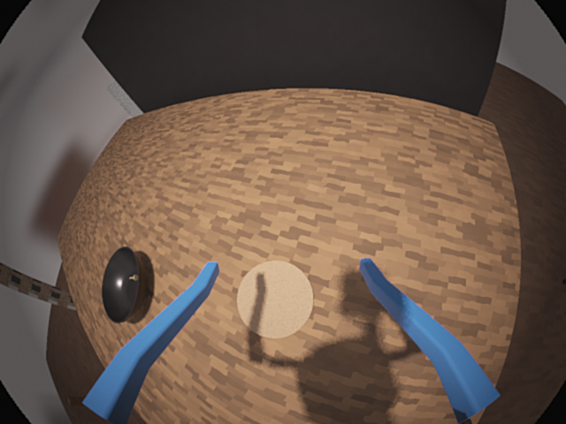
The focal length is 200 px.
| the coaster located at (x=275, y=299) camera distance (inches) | 8.4 |
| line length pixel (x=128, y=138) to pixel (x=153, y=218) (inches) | 22.2 |
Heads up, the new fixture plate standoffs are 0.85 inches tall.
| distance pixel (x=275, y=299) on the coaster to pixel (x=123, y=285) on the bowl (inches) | 11.9 |
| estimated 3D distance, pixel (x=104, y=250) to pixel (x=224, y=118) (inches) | 17.1 |
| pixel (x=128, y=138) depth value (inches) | 24.7 |
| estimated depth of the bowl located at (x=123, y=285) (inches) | 11.2 |
